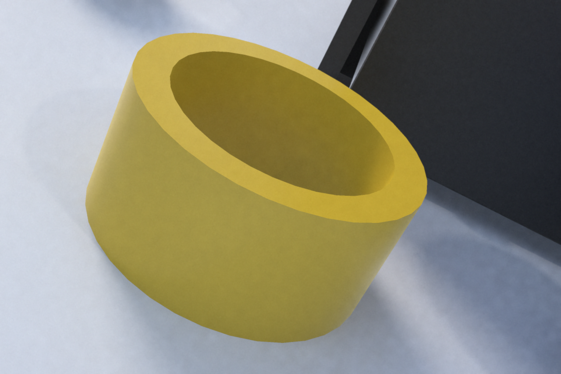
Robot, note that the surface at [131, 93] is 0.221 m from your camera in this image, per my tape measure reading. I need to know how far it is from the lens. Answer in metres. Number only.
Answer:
0.221
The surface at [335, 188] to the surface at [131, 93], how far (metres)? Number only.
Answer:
0.087
